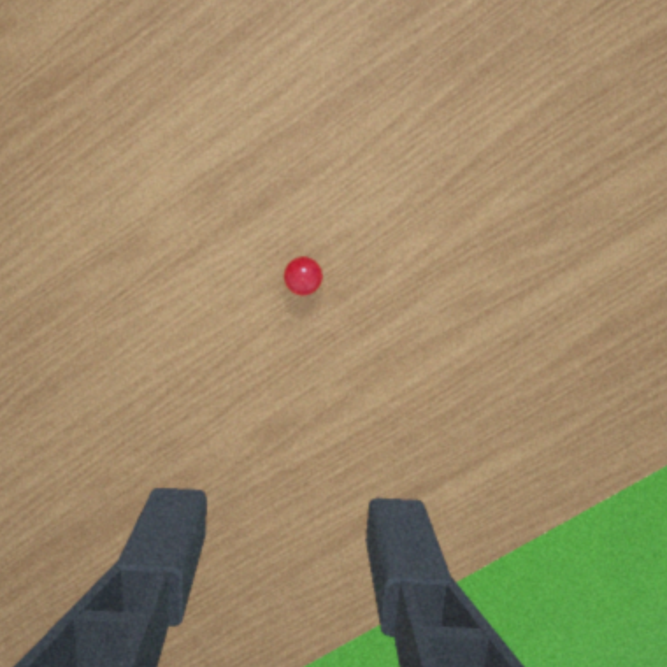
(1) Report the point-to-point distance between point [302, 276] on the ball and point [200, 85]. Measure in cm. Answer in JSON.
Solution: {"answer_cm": 15.9}
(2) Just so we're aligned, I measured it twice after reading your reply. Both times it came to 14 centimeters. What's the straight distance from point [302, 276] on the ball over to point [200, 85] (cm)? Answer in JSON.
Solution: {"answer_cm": 14}
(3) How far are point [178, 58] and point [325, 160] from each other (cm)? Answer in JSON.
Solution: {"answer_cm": 11.4}
